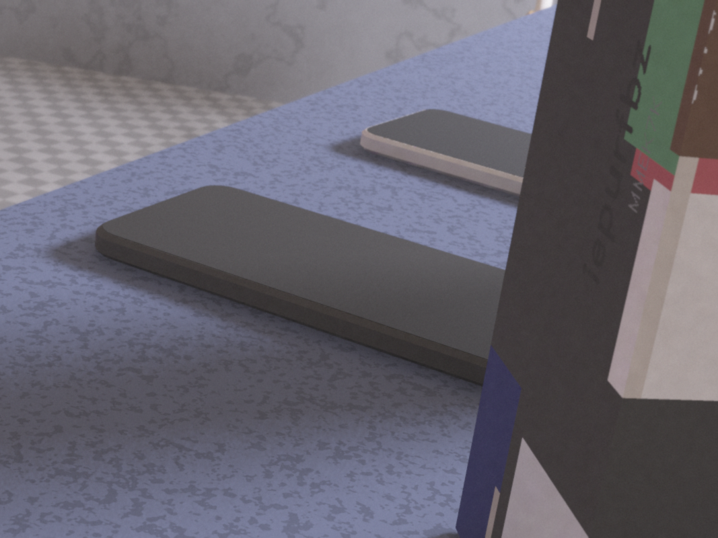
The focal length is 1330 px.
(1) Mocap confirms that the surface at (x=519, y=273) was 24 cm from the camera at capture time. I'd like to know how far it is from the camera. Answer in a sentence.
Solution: The distance from the camera to the surface at (x=519, y=273) is 24 cm.
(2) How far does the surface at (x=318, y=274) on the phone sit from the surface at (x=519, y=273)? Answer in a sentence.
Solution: Taking depth into account, the surface at (x=318, y=274) on the phone and the surface at (x=519, y=273) are 13.4 cm apart.
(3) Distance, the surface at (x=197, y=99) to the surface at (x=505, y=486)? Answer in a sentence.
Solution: In the real scene, the surface at (x=197, y=99) and the surface at (x=505, y=486) are separated by 280.7 cm, point to point.
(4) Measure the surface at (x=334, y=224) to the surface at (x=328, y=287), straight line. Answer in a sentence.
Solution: The vector from the surface at (x=334, y=224) to the surface at (x=328, y=287) has a length of 5.3 cm.
